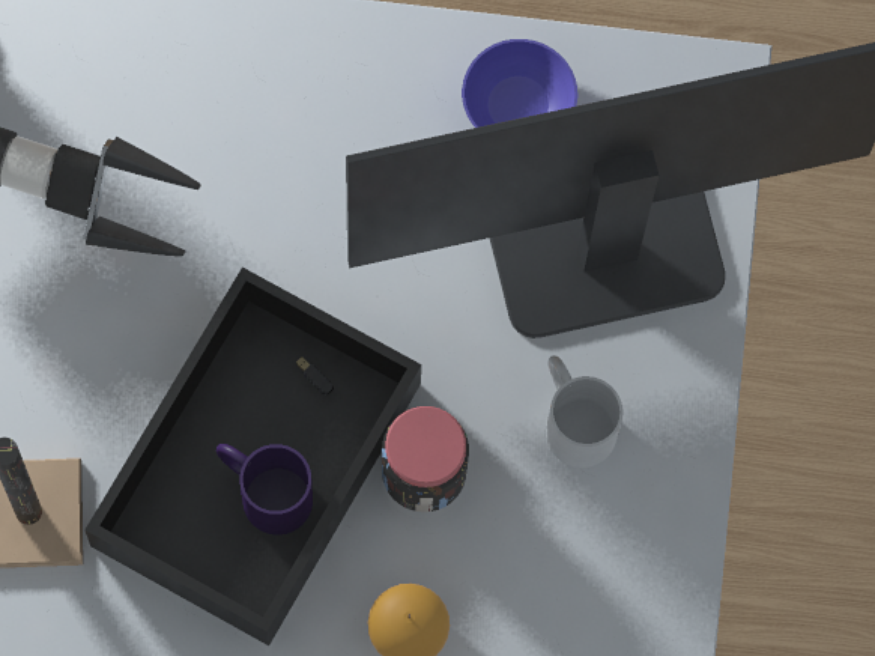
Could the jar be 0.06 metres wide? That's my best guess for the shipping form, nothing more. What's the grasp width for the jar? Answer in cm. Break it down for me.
Distance from the camera ≈ 339.0 cm
Opposite edges: (382, 458), (468, 458)
Size in pixels = 468 - 382 = 86 px
Focal length ≈ 3580 px
Physical size = distance from the camera · size in pixels / focal length = 339.0 · 86 / 3580 = 8.1 cm
